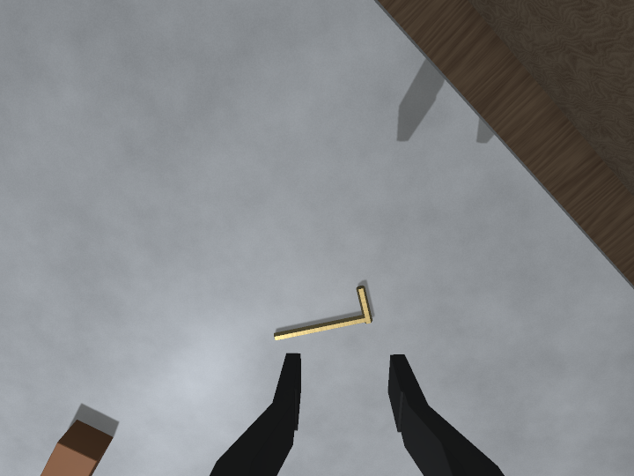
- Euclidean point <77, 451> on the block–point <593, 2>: 859 mm.
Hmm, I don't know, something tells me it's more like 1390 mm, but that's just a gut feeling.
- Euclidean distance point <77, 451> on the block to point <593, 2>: 859 mm.
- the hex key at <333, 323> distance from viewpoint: 270 mm.
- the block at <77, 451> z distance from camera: 287 mm.
